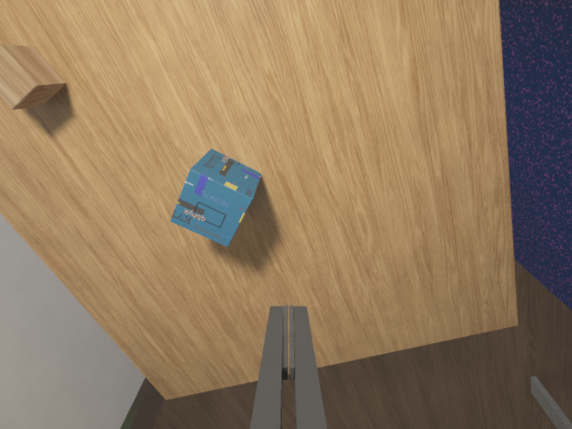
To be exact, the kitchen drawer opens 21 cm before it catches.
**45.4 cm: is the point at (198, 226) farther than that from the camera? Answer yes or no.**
no

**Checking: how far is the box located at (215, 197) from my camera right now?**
Roughly 37.4 cm.

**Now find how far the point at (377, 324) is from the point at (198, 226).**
They're about 41.1 cm apart.

